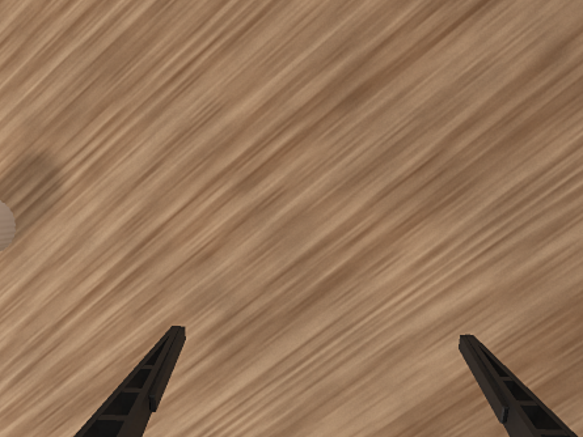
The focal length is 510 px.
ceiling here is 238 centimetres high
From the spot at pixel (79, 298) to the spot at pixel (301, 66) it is 18.3 centimetres.
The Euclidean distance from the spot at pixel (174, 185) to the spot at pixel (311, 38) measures 10.7 centimetres.
